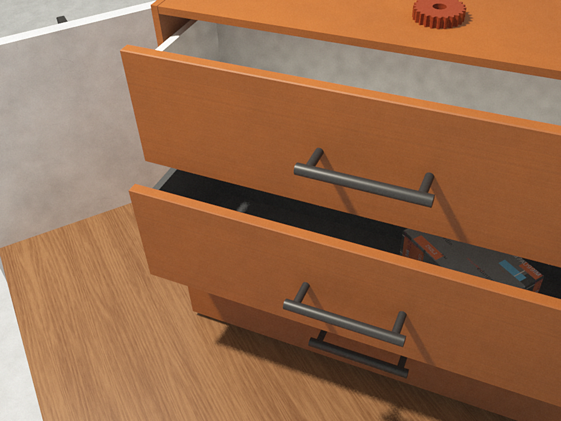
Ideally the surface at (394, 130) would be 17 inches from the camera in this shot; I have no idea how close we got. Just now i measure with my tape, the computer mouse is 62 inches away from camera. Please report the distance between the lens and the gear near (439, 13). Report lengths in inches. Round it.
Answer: Close to 22 inches.
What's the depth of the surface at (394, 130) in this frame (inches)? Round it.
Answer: About 20 inches.
